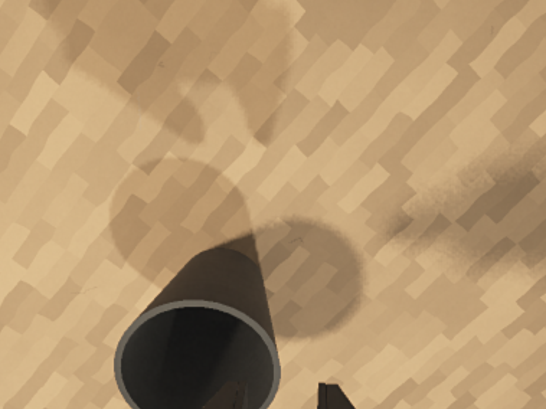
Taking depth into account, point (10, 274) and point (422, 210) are 24 cm apart.
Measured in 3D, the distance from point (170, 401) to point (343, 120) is 17 cm.
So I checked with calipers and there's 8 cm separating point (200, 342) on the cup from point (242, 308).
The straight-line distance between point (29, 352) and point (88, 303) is 5 cm.
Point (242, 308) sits 20 cm from the camera.
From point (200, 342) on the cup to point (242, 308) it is 8 cm.
